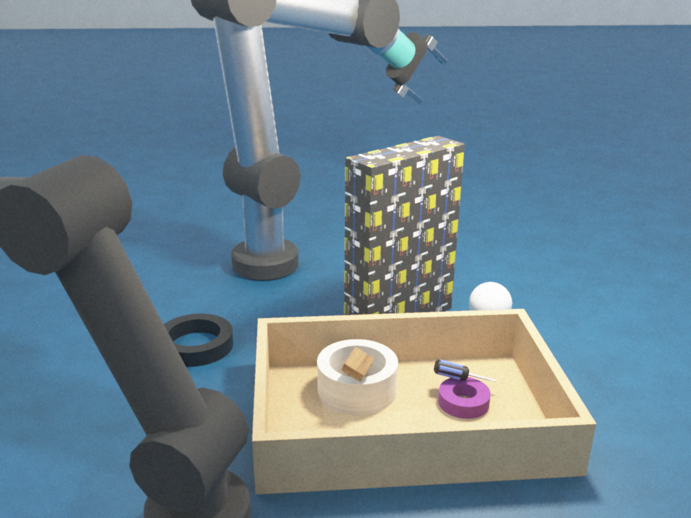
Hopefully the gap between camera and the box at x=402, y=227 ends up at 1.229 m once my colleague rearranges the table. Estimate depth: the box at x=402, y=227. The box at x=402, y=227 has a depth from the camera of 1.035 m.
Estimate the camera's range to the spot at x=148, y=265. The range from the camera to the spot at x=148, y=265 is 1.32 m.
